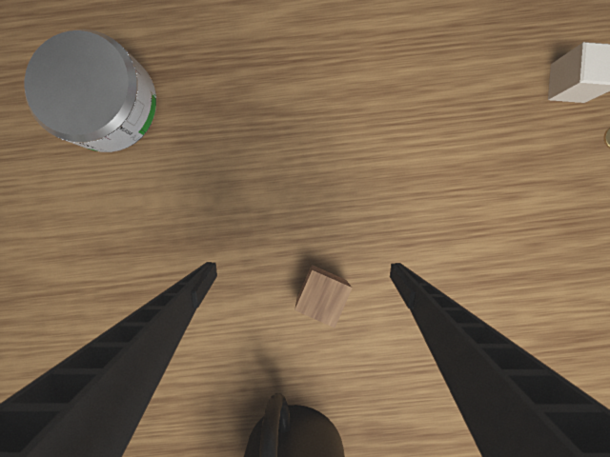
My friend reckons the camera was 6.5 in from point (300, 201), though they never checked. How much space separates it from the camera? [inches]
Depth: 9.3 in.
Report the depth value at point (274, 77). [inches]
Depth: 9.3 in.
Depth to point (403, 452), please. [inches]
Roughly 9.1 in.
